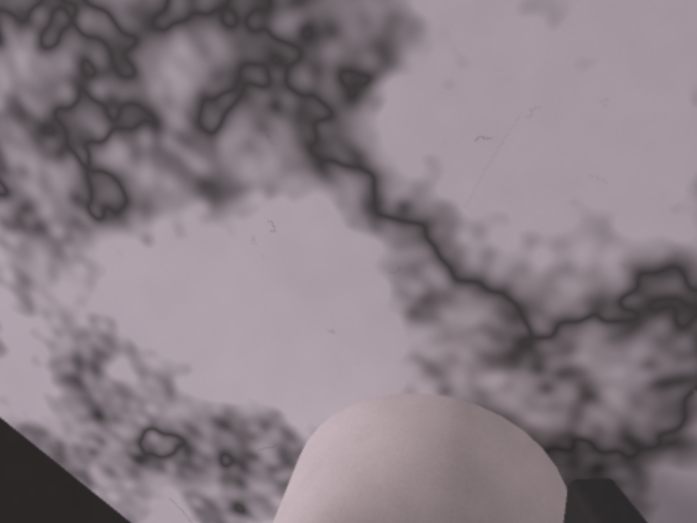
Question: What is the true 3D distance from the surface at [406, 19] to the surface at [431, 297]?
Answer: Approx. 6.2 centimeters

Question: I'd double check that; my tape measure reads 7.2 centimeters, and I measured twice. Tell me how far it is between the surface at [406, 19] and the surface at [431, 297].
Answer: 7.2 centimeters

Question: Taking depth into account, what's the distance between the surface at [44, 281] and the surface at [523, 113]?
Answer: Approx. 15.3 centimeters

